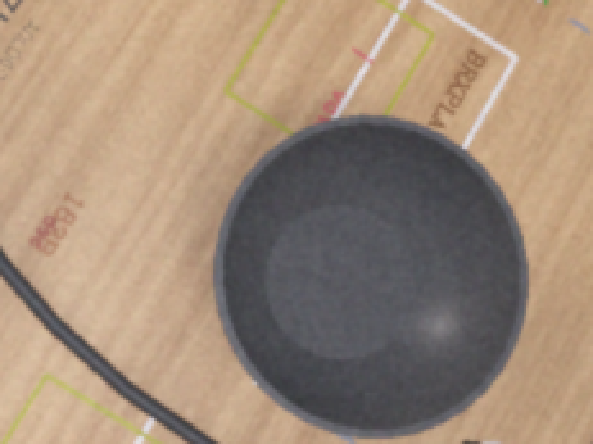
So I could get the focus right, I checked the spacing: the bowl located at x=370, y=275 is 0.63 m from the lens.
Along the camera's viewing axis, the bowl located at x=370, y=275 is 0.63 m out.
